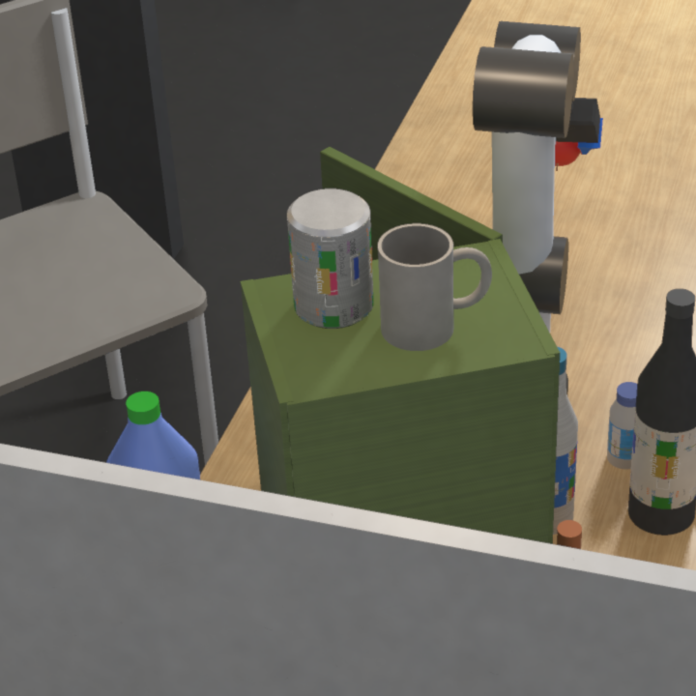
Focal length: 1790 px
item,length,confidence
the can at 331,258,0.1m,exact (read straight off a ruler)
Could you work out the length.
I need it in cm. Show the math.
True size = 10.0 cm (as stated)
There's nothing to calculate: the length is 10.0 cm.
